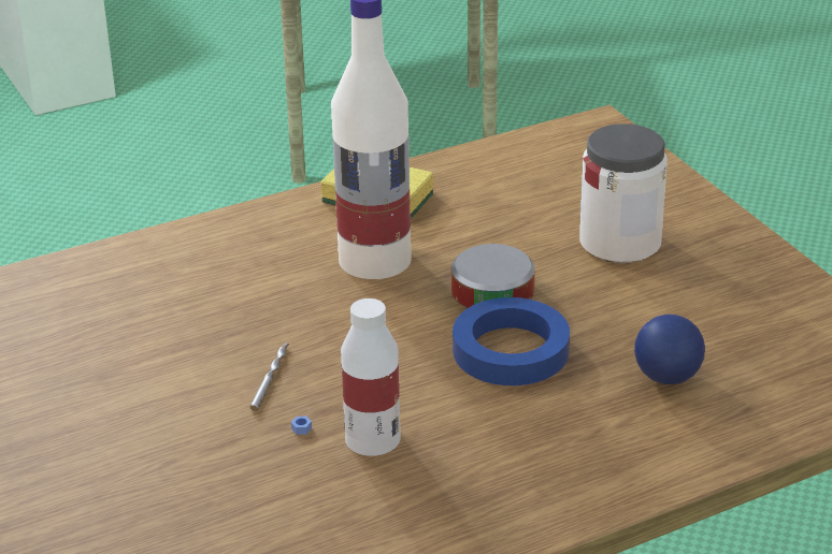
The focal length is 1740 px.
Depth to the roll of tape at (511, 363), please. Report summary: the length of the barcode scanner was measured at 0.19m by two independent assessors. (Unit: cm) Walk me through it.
Actual size: about 11.1 cm
Edge pixels: (453, 341), (569, 341)
Apparent size = 569 - 453 = 116 px
Distance = focal length * actual size / apparent size = 1740 * 11.1 / 116 = 166.5 cm
